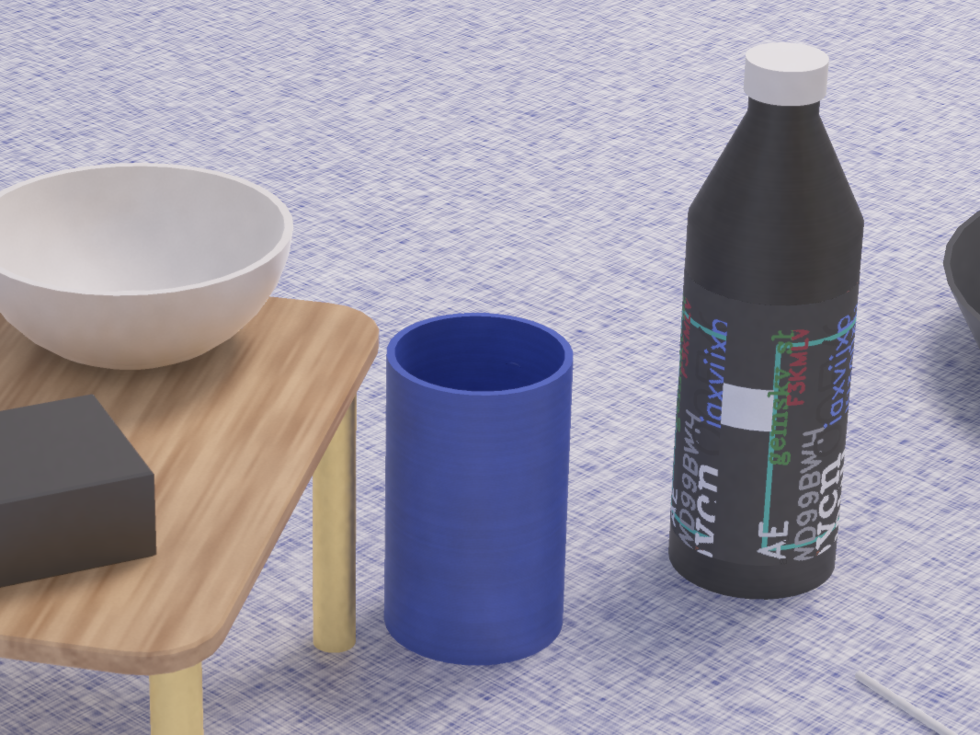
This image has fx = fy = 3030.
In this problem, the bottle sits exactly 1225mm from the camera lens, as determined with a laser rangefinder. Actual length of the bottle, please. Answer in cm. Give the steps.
Distance from the camera: about 122.5 cm (given)
Edge pixels: (745, 598), (789, 44)
Size in the image = sqrt((789 - 745)^2 + (598 - 44)^2) = 556 px
Real size = distance from the camera * size in the image / focal length = 122.5 * 556 / 3030 = 22.5 cm
